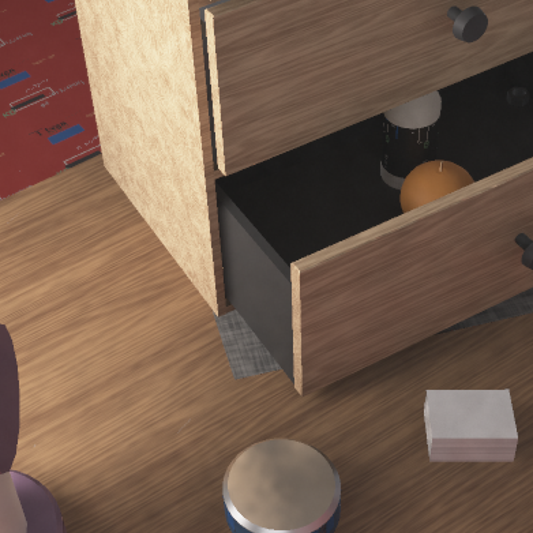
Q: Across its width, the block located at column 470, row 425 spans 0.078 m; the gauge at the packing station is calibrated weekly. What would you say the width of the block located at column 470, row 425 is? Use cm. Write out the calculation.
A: Actual size ≈ 7.8 cm (your figure)
So the width is 7.8 cm.
